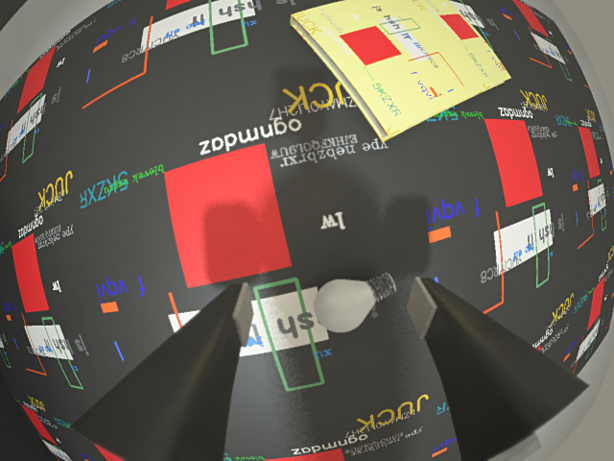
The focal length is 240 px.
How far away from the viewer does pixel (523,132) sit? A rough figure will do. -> 6 inches
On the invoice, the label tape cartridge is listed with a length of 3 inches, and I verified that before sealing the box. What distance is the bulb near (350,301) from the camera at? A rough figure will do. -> 5 inches
